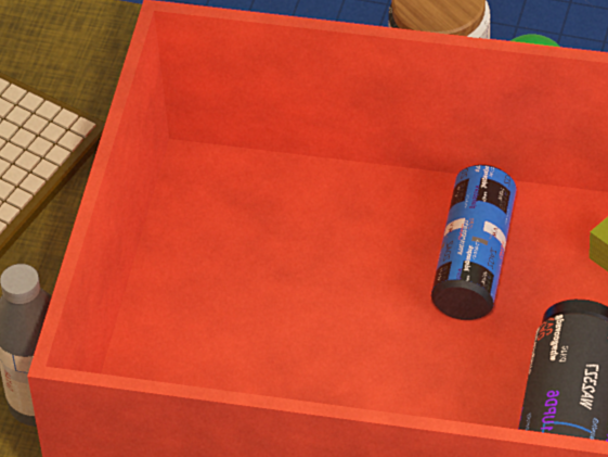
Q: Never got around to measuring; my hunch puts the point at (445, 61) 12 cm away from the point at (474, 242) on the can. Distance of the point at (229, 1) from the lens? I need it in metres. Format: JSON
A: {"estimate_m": 4.21}
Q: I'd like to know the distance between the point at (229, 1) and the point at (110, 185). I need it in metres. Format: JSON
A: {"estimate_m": 1.64}
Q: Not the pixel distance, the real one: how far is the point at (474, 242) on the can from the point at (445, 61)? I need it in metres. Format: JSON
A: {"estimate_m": 0.15}
